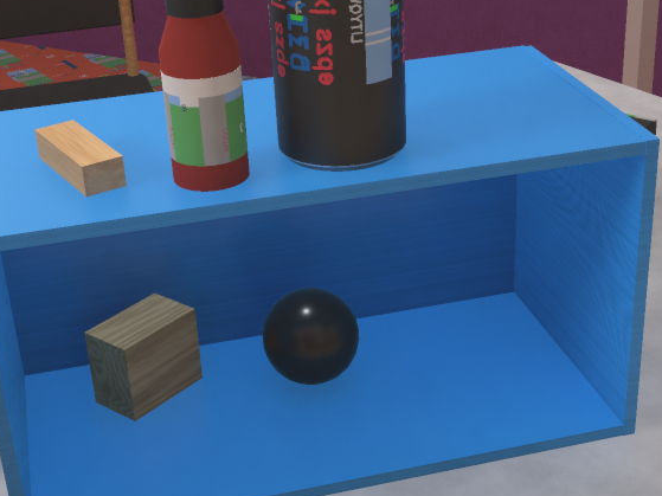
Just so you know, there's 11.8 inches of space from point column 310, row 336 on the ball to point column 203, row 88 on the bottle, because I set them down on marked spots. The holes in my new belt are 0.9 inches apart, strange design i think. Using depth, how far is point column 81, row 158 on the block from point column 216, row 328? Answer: 13.4 inches
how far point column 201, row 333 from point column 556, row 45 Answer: 156.9 inches
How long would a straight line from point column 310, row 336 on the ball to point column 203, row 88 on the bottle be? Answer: 11.8 inches
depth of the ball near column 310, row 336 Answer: 41.3 inches
